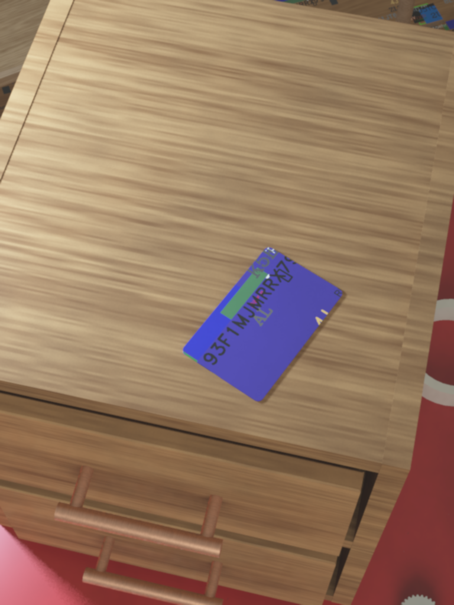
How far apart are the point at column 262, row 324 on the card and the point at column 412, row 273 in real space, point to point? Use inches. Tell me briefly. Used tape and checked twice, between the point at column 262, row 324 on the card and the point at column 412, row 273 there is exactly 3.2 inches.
3.2 inches, as you mentioned.
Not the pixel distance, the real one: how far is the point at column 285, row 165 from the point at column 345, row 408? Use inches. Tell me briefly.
It comes to 5.6 inches.
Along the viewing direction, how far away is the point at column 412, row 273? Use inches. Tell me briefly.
That's 21.3 inches.
